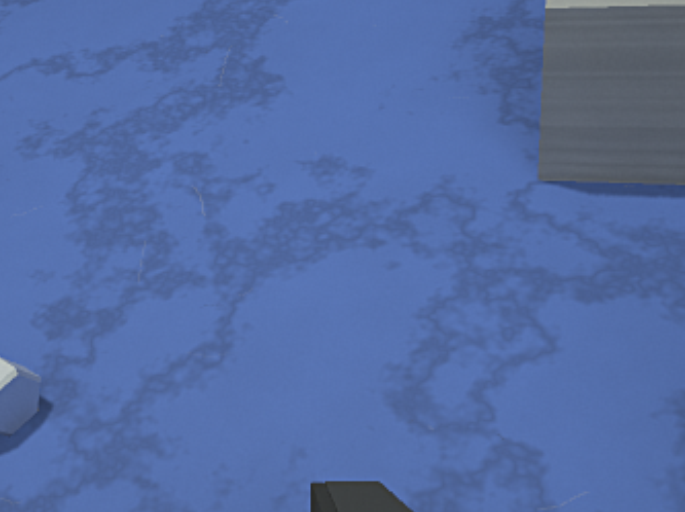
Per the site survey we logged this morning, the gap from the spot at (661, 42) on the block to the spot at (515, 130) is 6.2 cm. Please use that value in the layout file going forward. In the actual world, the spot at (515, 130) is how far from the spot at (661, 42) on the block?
6.2 cm
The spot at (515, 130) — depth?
Roughly 31 cm
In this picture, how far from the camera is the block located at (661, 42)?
Roughly 25.5 cm
